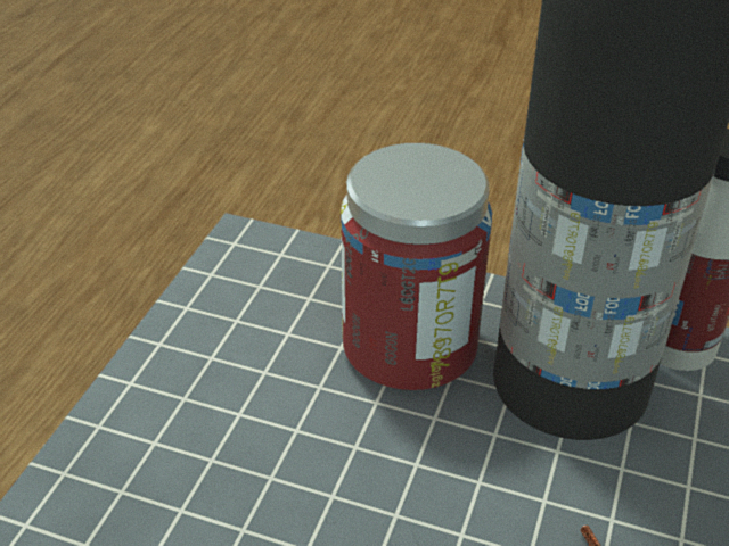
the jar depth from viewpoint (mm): 485
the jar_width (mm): 76
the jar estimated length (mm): 134
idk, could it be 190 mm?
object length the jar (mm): 134
